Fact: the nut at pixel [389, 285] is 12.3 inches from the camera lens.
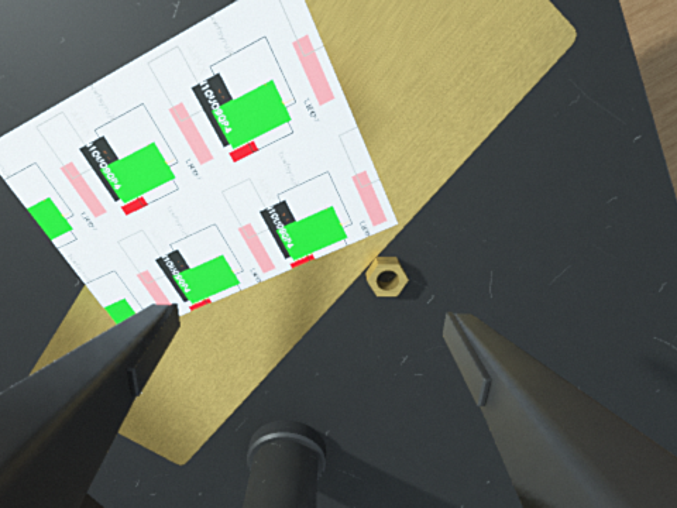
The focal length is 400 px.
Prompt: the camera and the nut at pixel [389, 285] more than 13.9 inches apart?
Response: no

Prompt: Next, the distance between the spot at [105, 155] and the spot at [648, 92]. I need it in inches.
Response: 45.4 inches

